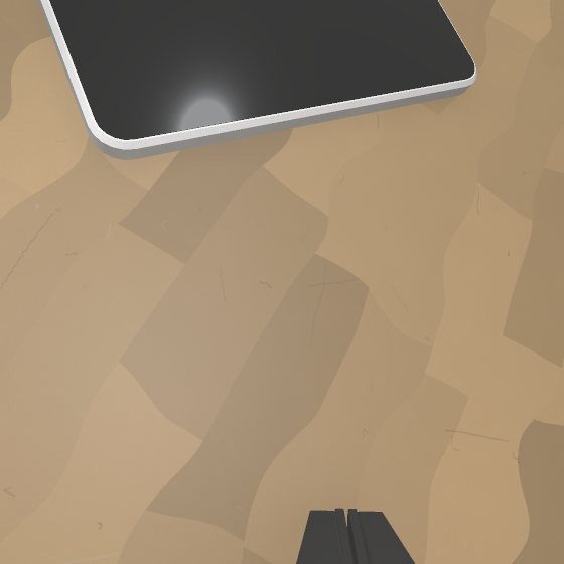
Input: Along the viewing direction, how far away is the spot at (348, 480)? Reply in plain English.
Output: Somewhere near 12.5cm.
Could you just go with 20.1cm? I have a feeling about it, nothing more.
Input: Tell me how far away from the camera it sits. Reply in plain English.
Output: Approximately 12.5cm.
